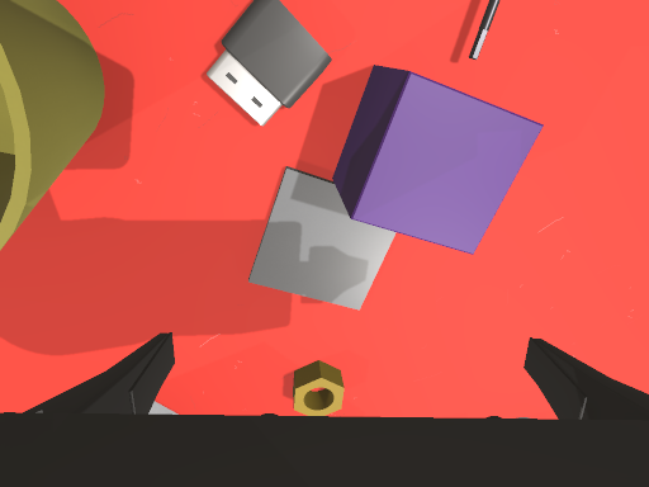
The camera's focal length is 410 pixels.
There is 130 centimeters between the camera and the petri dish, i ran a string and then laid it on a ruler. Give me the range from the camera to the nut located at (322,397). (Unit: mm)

226 mm

